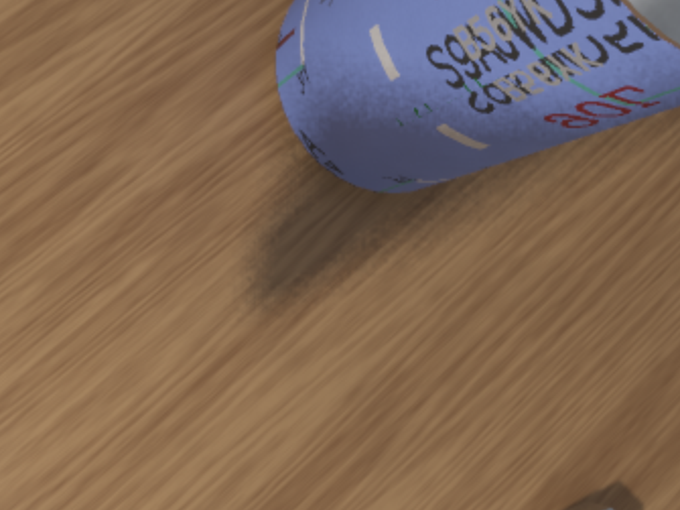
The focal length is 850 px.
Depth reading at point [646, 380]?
approx. 276 mm
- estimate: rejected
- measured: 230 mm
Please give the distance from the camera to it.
230 mm
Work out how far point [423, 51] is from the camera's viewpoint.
approx. 140 mm
